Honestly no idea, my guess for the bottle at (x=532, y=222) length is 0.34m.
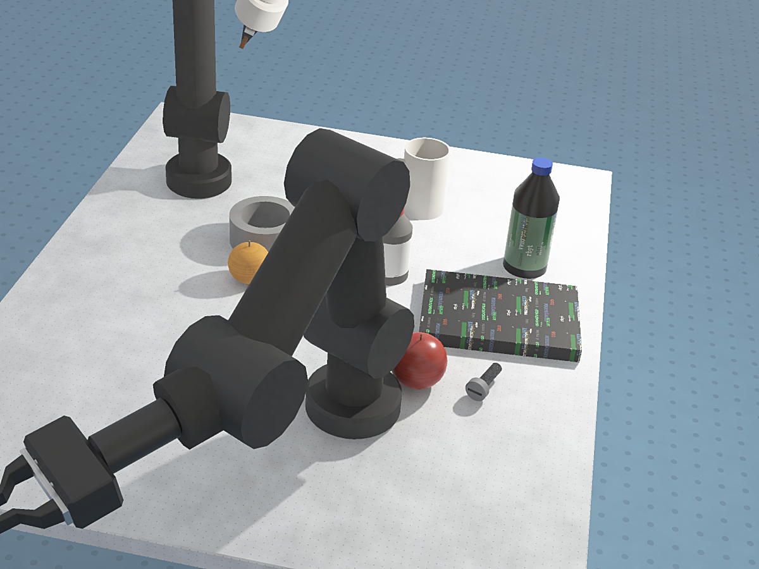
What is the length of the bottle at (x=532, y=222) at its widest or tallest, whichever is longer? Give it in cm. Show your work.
Distance from the camera ≈ 169.8 cm
Opposite edges: (523, 278), (543, 157)
Apparent size = √((543 - 523)² + (278 - 157)²) = 123 px
Focal length ≈ 1140 px
True size = distance from the camera × apparent size / focal length = 169.8 × 123 / 1140 = 18.3 cm
